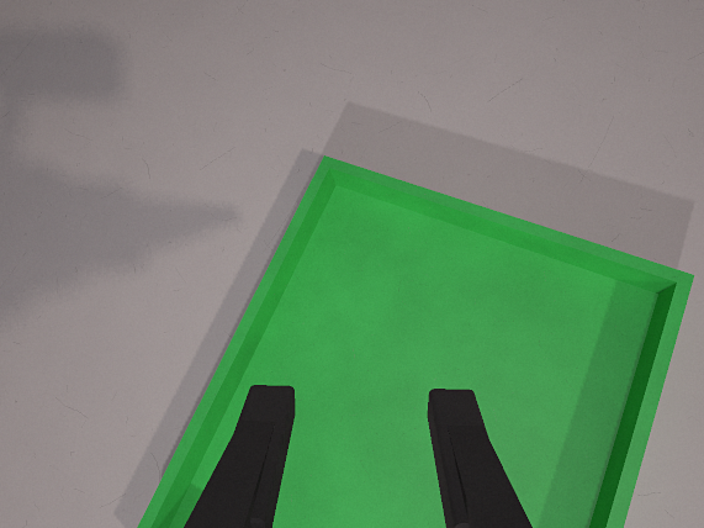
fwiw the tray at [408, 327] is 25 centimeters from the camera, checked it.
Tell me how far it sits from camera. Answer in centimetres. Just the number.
25

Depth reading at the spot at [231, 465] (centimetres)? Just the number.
8.6

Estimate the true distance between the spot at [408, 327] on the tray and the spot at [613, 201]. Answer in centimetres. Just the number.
12.4

